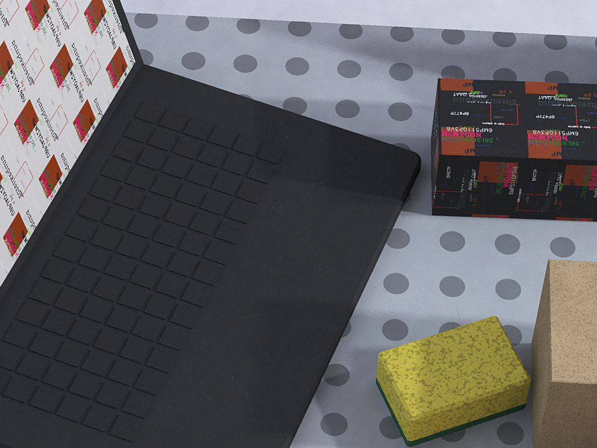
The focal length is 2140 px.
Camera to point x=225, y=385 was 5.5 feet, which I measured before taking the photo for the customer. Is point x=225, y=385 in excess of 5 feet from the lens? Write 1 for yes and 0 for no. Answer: 1
